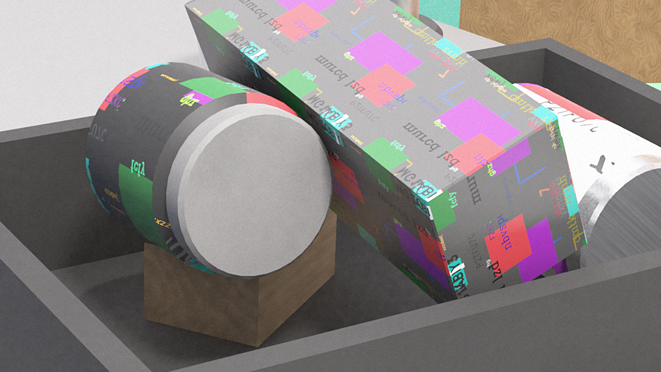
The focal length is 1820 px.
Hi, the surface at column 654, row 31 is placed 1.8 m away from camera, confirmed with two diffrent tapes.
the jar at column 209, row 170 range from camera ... 0.857 m
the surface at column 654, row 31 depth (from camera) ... 1.8 m
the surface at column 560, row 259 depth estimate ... 0.875 m
